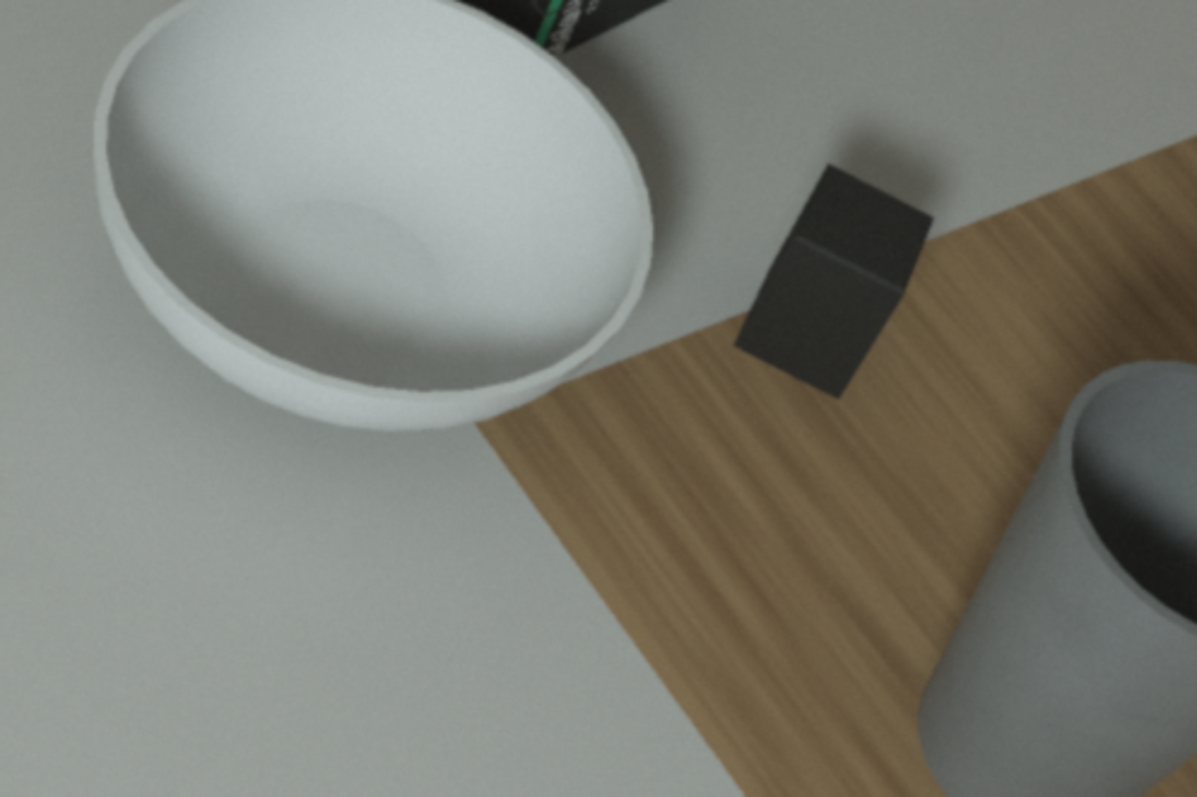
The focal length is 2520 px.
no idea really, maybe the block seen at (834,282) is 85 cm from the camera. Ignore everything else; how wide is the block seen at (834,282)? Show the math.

Distance ~ 67.4 cm
Edges: (779, 253), (893, 312)
Size in the image = sqrt((893 - 779)**2 + (312 - 253)**2) = 128 px
Real size = distance * size in the image / focal length = 67.4 * 128 / 2520 = 3.4 cm
